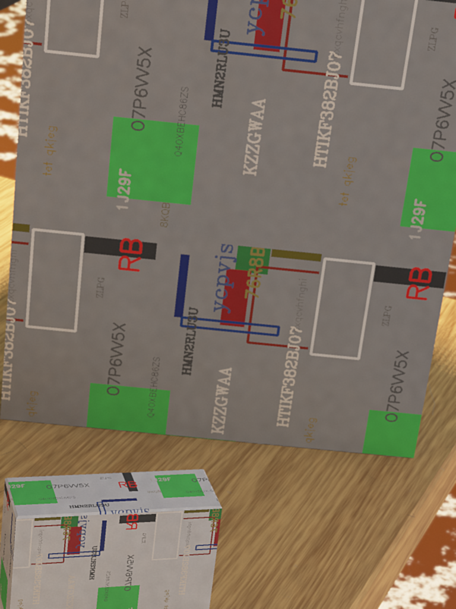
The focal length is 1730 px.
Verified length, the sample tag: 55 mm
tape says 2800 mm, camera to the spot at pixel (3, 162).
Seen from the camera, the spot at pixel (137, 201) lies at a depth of 801 mm.
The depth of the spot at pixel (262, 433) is 855 mm.
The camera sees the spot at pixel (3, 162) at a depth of 2800 mm.
